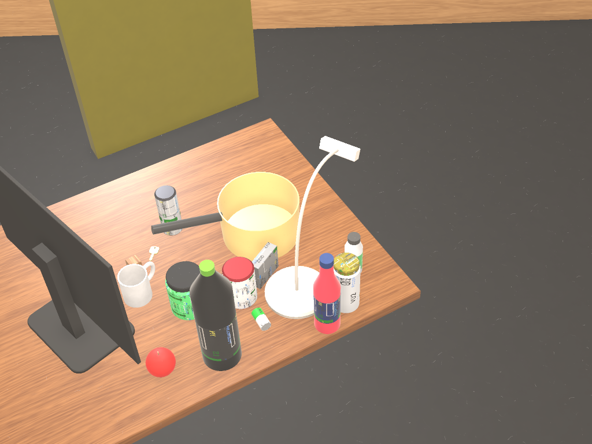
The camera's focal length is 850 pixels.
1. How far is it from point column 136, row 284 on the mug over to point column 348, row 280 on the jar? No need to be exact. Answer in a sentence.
That's roughly 0.5 m.
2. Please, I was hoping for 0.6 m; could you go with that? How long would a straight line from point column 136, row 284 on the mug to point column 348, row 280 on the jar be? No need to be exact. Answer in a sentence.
That's roughly 0.5 m.
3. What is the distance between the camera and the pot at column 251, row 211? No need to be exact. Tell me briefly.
About 2.2 m from the camera.
